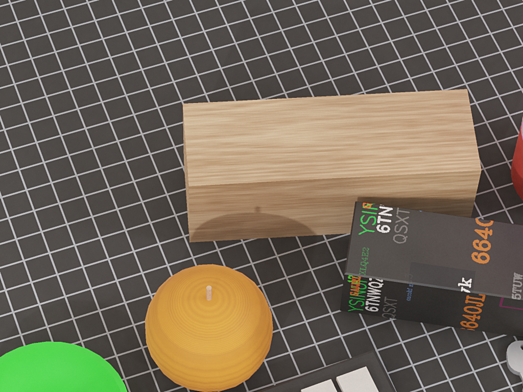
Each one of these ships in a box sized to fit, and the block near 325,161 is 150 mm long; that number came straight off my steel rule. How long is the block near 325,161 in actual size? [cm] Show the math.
Actual size ~ 15.0 cm (from the question)
Answer: 15.0 cm
